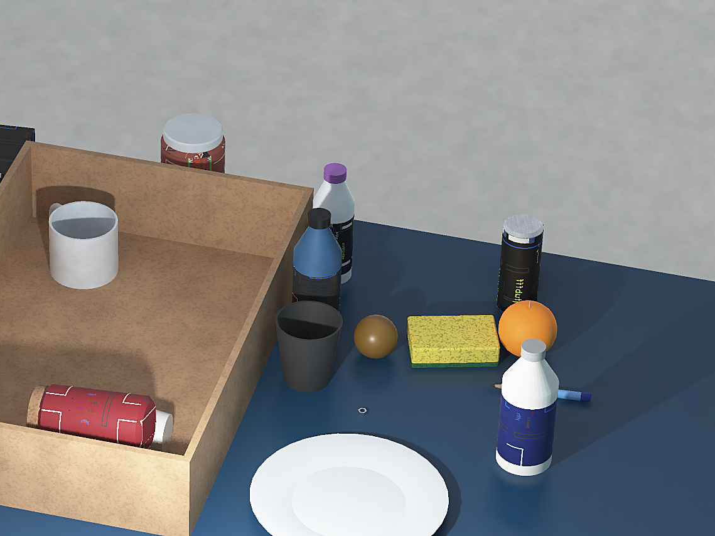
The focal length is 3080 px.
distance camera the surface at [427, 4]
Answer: 5.95 m.
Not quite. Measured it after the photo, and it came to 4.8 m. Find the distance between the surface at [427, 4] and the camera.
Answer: 4.8 m.
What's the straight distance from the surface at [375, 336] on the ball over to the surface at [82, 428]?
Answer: 0.36 m.
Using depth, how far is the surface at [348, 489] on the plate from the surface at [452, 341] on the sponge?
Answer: 0.25 m.
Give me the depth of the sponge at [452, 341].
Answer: 3.2 m.
